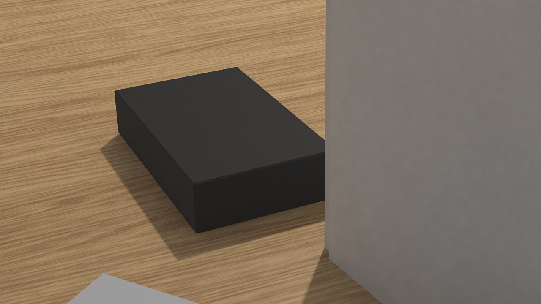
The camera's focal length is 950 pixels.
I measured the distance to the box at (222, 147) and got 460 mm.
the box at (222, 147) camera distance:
460 mm
